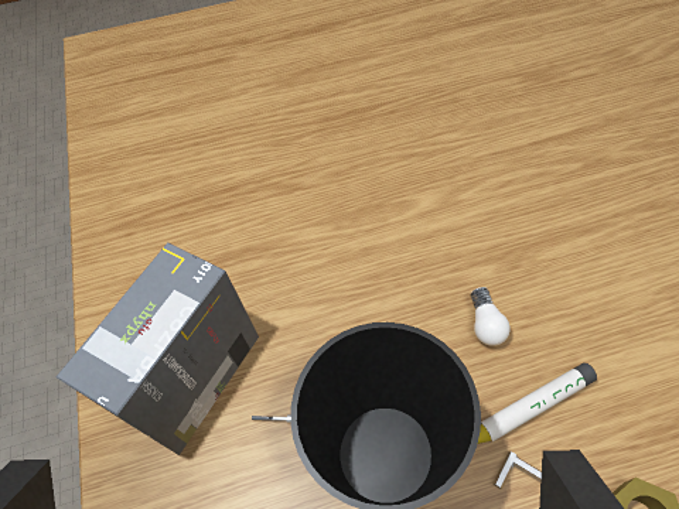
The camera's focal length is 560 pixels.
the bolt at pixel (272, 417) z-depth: 37.5cm
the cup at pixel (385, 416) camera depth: 37cm
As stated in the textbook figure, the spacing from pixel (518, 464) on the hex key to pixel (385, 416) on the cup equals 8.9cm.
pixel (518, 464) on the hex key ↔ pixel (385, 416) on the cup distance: 8.9cm
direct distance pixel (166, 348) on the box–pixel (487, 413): 21.2cm
